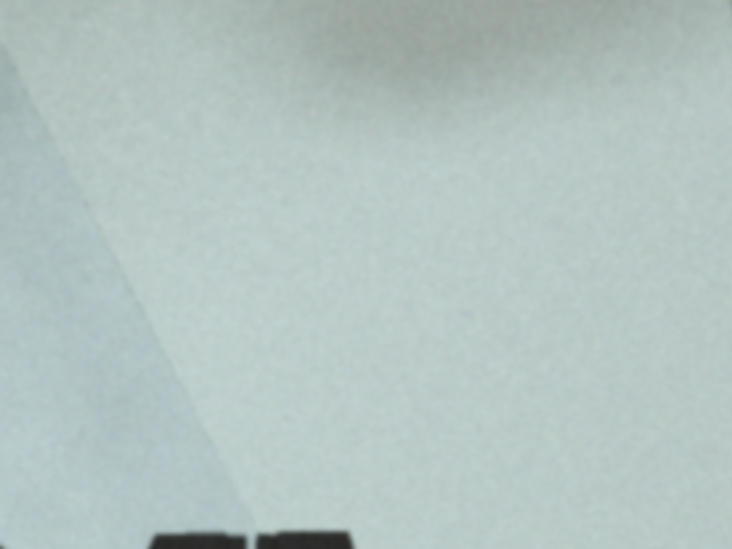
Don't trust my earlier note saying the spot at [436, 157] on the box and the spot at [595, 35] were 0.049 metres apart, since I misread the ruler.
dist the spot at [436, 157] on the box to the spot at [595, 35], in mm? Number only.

36

